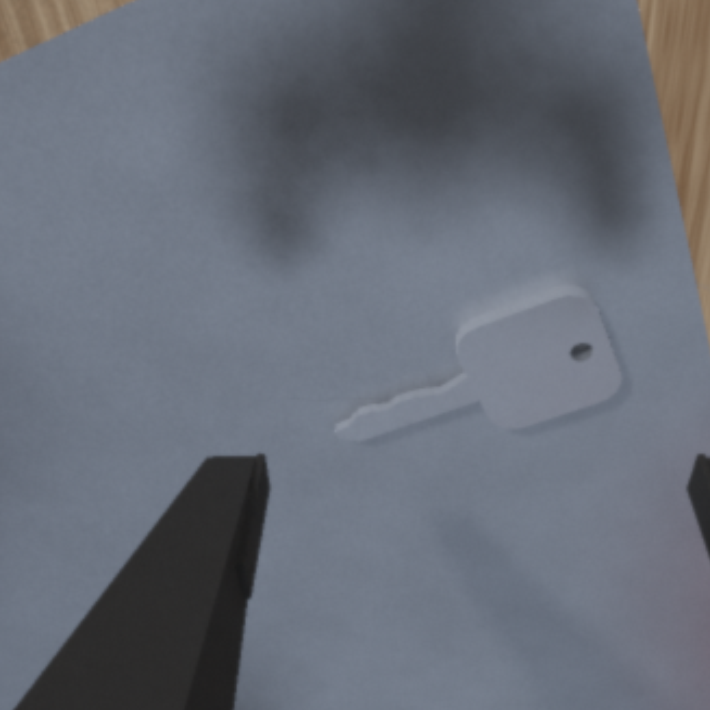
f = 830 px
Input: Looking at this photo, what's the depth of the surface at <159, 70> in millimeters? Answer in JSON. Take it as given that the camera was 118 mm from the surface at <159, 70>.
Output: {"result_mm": 118}
